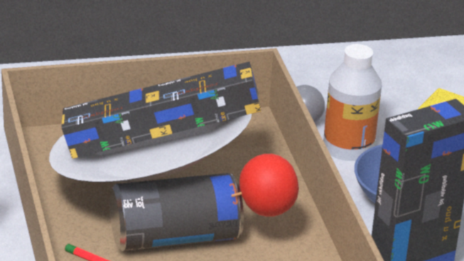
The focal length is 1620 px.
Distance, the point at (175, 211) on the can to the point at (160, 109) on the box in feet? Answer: ~0.4 feet
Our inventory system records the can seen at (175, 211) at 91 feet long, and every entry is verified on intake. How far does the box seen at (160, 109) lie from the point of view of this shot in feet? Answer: Estimated at 5.2 feet.
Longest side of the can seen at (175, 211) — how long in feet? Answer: About 0.4 feet, going by the photo. Is 91 feet a typo?
